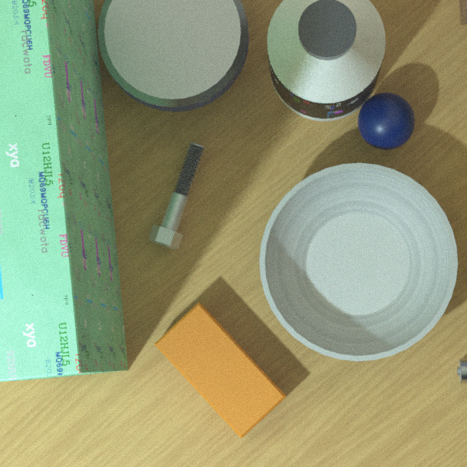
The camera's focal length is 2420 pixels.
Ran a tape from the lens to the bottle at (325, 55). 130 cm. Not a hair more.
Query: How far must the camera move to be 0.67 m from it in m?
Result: 0.63
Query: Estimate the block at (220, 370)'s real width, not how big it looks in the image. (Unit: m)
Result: 0.04
